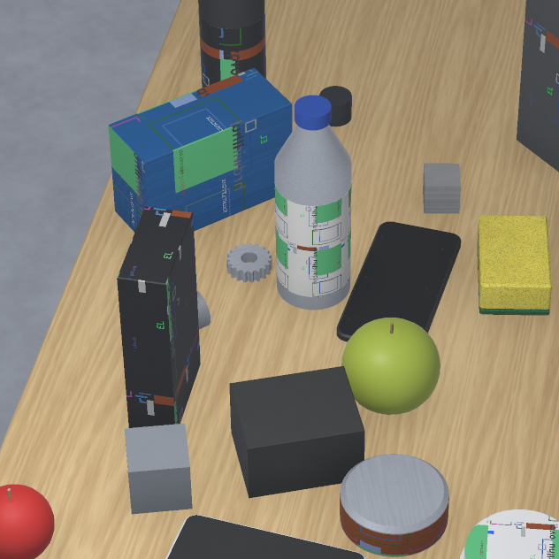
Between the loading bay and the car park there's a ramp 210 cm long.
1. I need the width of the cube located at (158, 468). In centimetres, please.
5 cm.
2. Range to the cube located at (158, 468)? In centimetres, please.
188 cm.
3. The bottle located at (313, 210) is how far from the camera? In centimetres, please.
201 cm.
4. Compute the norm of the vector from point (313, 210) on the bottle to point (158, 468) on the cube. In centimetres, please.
27 cm.
